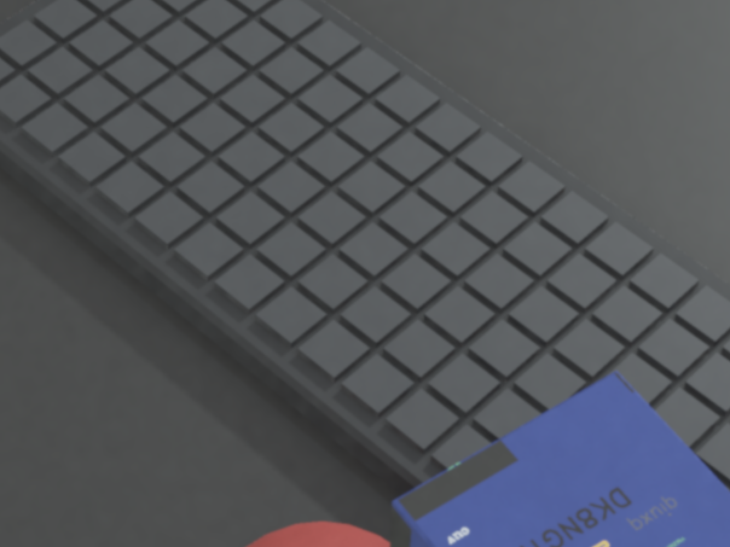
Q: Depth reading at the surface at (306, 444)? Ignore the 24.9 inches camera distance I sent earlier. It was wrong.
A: around 25.7 inches
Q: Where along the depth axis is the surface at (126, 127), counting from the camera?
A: around 28 inches
